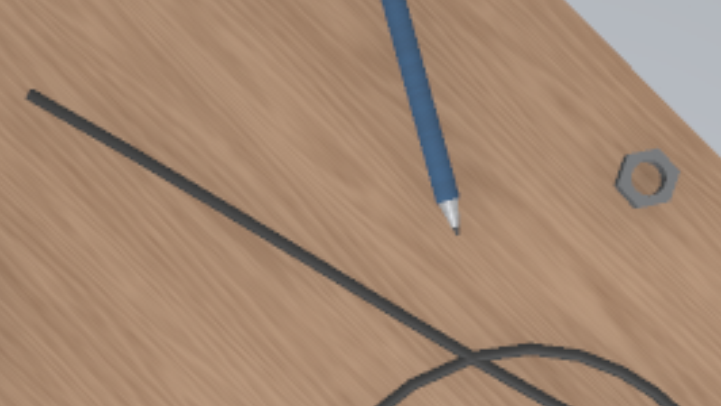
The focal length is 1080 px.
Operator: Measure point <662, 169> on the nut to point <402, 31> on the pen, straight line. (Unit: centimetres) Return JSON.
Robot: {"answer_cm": 10.3}
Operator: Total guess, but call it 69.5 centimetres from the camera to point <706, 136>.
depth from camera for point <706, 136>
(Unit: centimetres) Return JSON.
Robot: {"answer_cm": 99.4}
